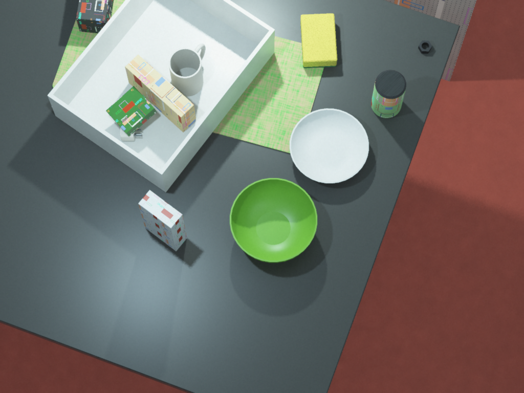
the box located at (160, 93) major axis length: 0.6 ft
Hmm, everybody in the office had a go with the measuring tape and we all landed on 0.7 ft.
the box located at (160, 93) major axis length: 0.7 ft
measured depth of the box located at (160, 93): 11.1 ft
